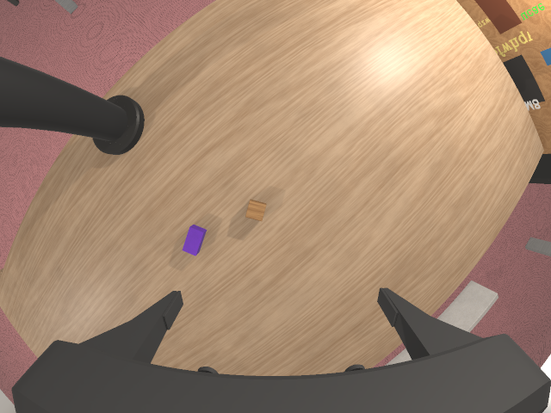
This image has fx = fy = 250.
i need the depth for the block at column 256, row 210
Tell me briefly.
Its depth is about 32.2 centimetres.
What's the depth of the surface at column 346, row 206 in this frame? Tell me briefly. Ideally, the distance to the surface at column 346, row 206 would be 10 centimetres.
It's roughly 35.1 centimetres from the lens.
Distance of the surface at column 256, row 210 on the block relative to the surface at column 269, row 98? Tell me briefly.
Straight line: 15.7 centimetres.
